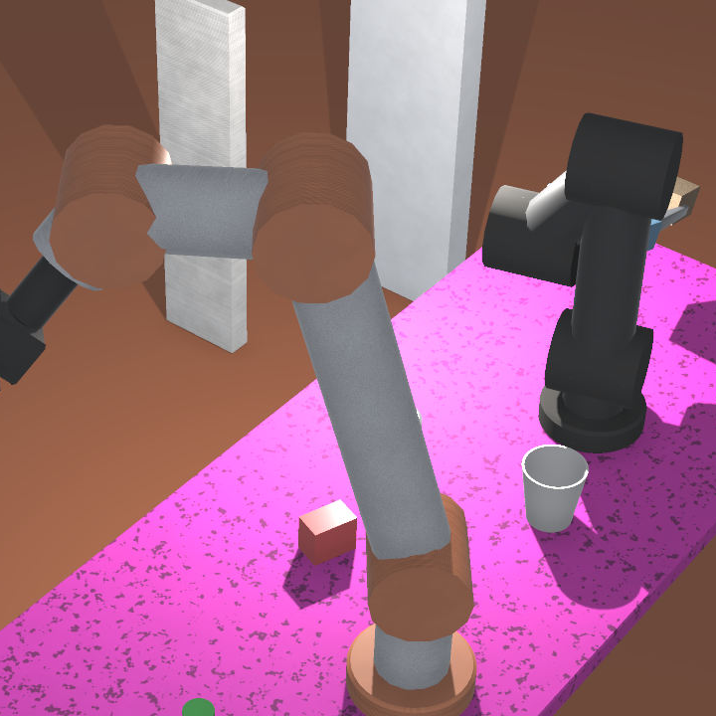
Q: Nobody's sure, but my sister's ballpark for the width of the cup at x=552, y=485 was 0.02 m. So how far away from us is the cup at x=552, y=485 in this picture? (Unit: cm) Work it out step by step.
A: True size ≈ 6.7 cm
Opposite edges: (524, 488), (582, 488)
Size in pixels = 582 − 524 = 58 px
Focal length ≈ 1960 px
Depth = focal length × true size ÷ size in pixels = 1960 × 6.7 ÷ 58 = 226.4 cm
